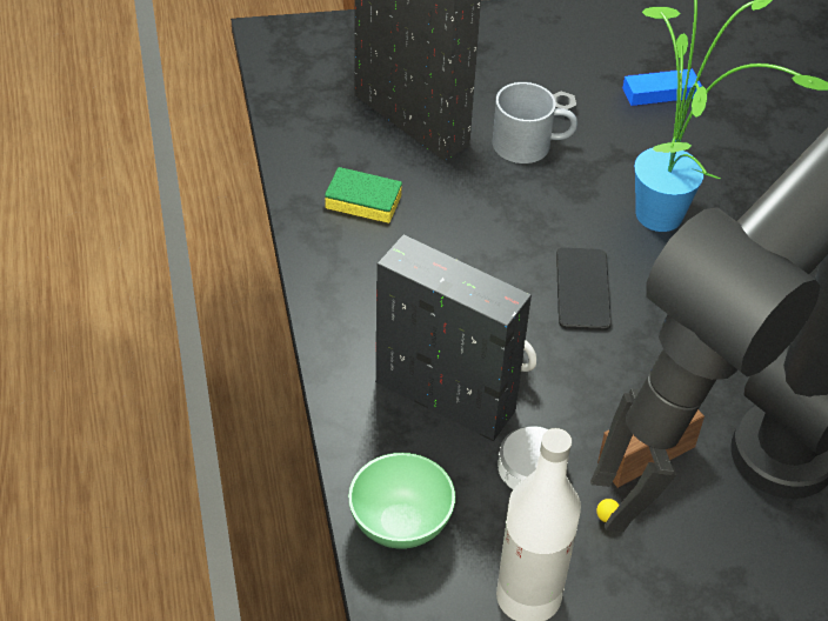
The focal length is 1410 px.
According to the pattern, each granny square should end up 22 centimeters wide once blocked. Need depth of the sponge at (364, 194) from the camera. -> Somewhere near 198 centimeters.
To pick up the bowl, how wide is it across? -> Roughly 12 centimeters.
